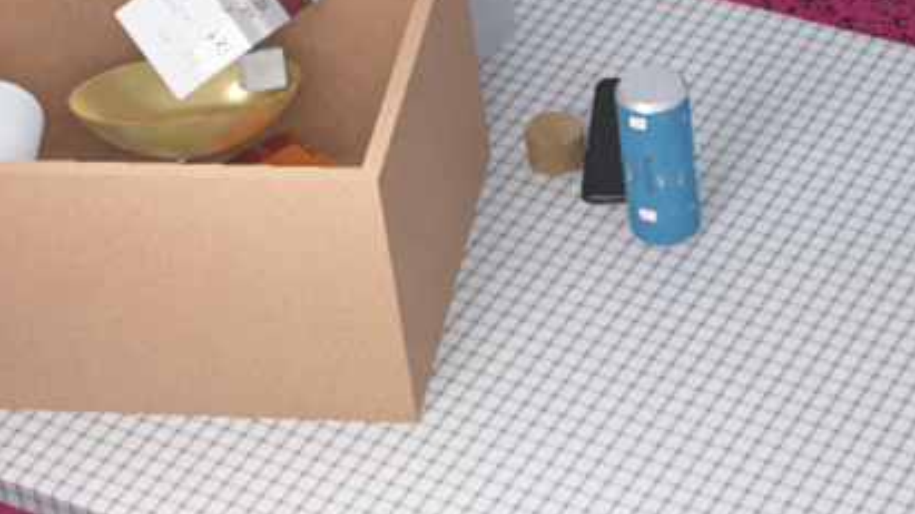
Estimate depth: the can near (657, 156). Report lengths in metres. 2.48 meters
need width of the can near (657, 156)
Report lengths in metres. 0.05 meters
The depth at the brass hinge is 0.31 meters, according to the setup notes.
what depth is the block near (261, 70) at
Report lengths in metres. 2.5 meters
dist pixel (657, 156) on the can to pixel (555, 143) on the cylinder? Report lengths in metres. 0.14 meters
